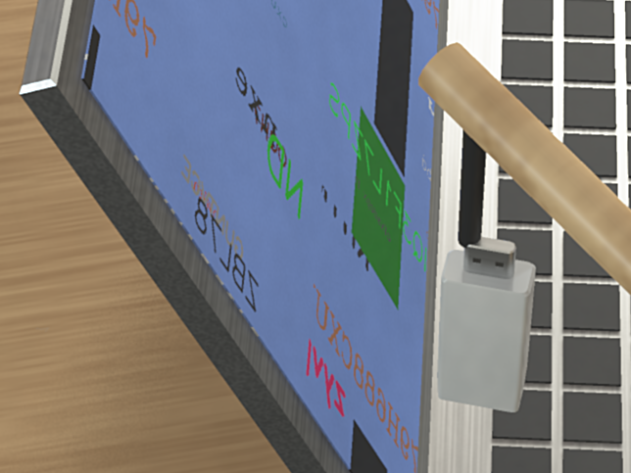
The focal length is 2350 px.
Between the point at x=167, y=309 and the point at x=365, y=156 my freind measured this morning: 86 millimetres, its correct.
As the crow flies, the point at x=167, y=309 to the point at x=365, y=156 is 86 millimetres.
